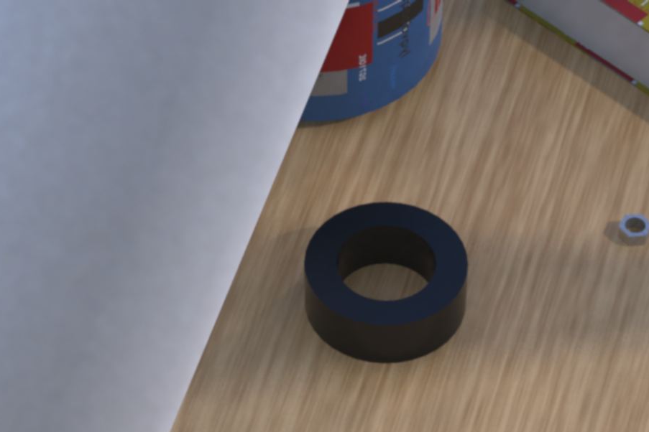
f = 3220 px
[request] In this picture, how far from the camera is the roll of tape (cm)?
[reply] Maybe 101.4 centimetres.
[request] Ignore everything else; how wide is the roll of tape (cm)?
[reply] That'd be about 5.2 centimetres.
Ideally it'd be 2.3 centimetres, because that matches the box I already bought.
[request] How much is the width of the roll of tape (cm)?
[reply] I'd estimate 5.2 centimetres.
